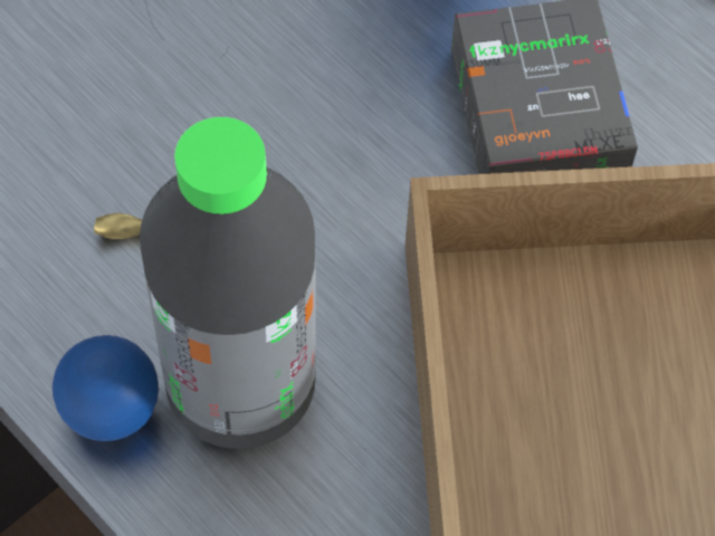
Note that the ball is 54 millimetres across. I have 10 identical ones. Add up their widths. 540 millimetres.
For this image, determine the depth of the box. 1046 millimetres.
